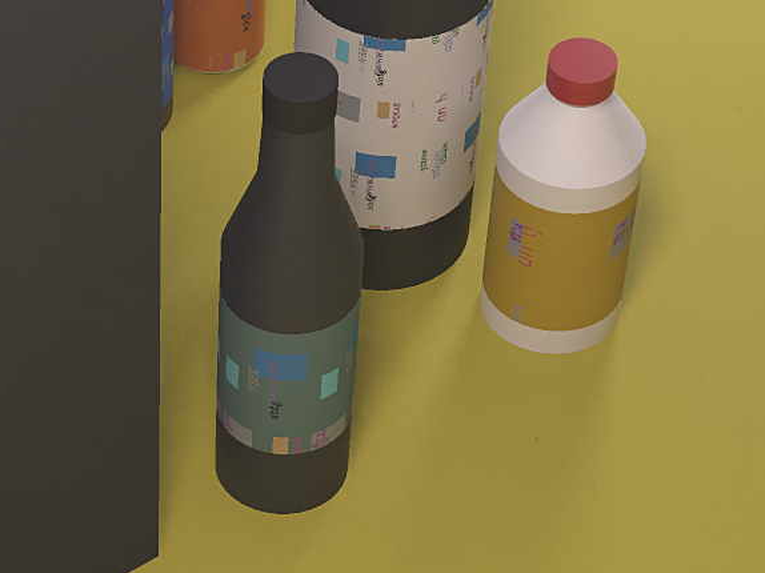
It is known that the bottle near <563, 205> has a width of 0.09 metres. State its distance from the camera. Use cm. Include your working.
Physical span: about 9.0 cm, as given
Edges: (494, 185), (636, 205)
Span in the image = sqrt((636 - 494)^2 + (205 - 185)^2) = 143 px
Focal length: about 3210 px
Depth = focal length * physical span / span in the image = 3210 * 9.0 / 143 = 202.0 cm
